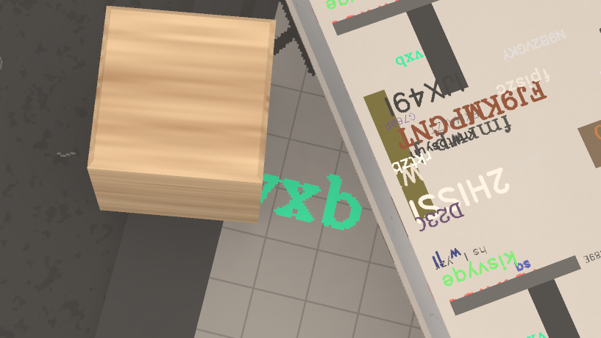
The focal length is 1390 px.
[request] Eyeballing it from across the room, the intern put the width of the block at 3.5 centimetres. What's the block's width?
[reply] Just about 4.1 centimetres.
